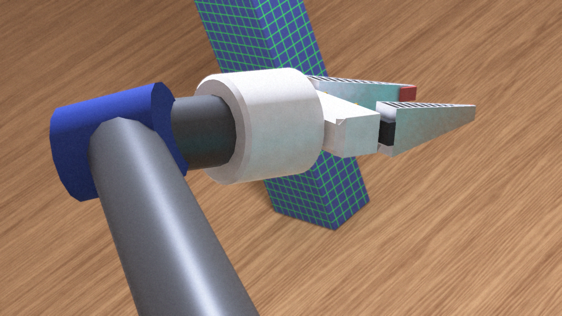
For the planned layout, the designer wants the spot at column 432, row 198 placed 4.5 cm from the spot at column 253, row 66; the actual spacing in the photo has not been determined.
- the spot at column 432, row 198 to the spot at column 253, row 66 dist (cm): 44.9
